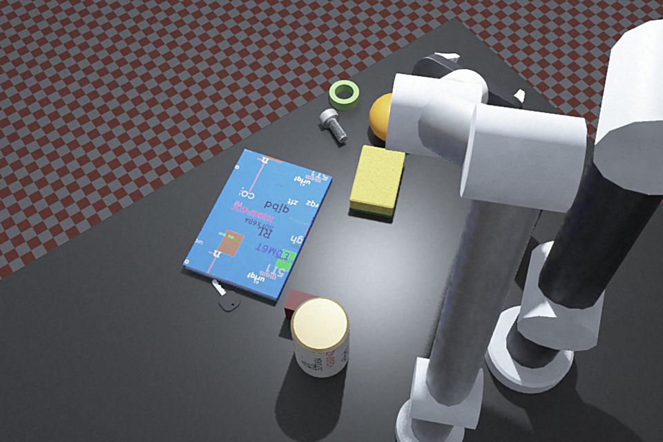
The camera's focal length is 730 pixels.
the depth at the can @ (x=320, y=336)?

It's 35.2 inches away.

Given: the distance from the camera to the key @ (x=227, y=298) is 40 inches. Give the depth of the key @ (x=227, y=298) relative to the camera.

That's 40 inches.

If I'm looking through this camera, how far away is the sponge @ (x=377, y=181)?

It's 42.2 inches away.

